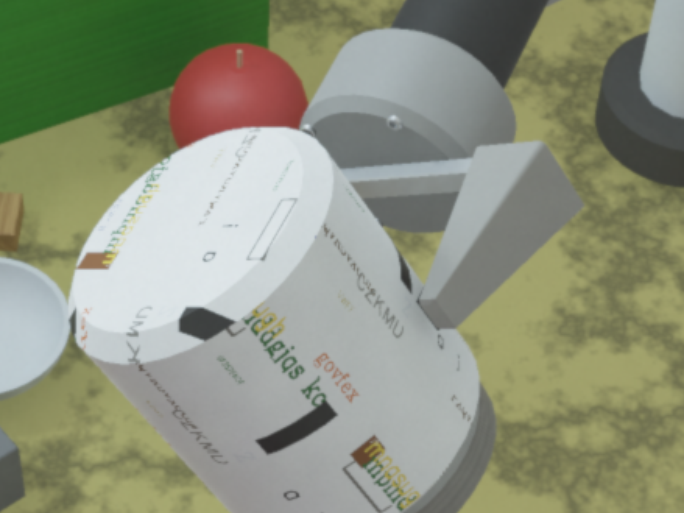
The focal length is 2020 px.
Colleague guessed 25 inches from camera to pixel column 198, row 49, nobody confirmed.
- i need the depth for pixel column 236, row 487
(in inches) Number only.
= 23
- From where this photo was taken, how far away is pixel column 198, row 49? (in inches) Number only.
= 43
